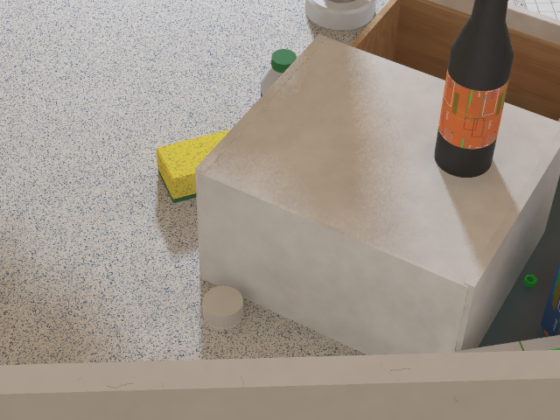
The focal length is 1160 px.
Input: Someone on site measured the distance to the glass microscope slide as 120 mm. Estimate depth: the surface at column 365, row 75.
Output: approx. 1300 mm
